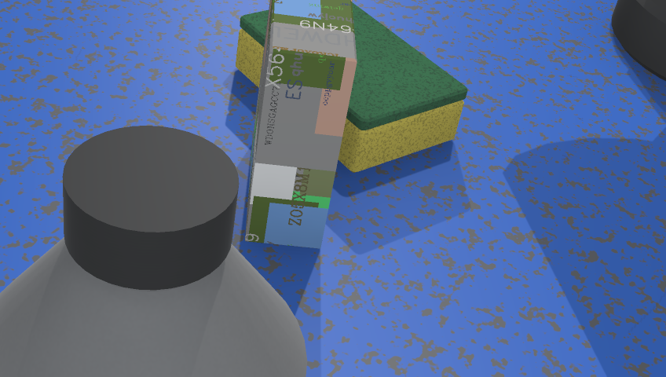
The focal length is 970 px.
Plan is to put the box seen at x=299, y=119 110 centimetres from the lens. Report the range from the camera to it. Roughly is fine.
34 centimetres.

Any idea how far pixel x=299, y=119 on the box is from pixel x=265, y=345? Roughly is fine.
17 centimetres.

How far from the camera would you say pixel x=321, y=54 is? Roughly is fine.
33 centimetres.

